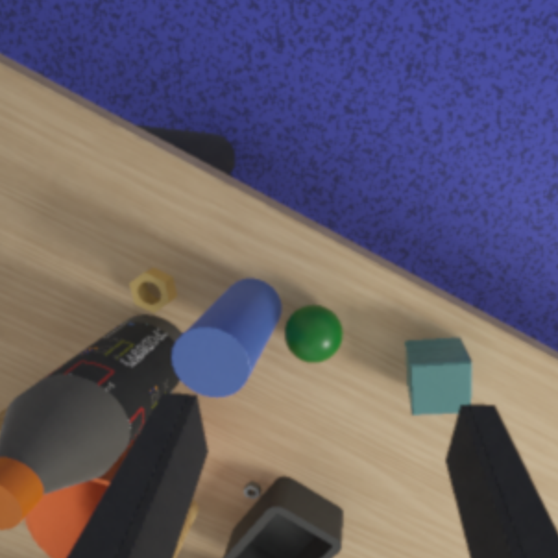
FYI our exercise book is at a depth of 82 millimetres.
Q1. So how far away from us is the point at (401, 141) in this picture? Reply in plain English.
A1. Its depth is about 839 millimetres.

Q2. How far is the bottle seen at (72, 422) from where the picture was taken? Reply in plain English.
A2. Its depth is about 214 millimetres.

